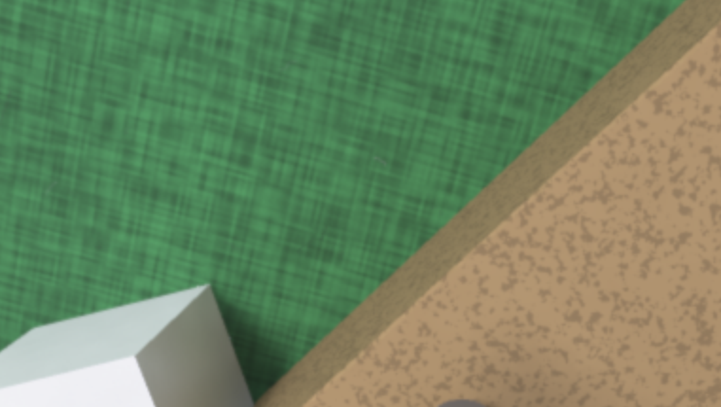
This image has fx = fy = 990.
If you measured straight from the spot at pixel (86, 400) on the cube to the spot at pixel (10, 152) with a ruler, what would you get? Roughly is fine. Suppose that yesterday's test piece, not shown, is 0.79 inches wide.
~4 inches.

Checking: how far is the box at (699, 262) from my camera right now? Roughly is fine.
~9 inches.

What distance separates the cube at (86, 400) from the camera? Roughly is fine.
~11 inches.

